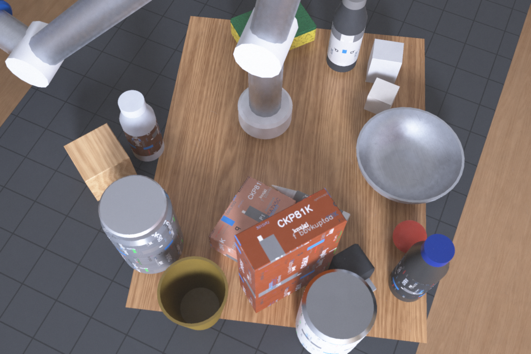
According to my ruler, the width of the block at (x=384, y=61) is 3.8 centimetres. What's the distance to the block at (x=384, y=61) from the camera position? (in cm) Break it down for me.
True span ≈ 3.8 cm, as given
Endpoints: (368, 60), (401, 64)
Span in the image = √((401 - 368)² + (64 - 60)²) = 33 px
Focal length ≈ 560 px
Depth = focal length × true span / span in the image = 560 × 3.8 / 33 = 64.5 cm
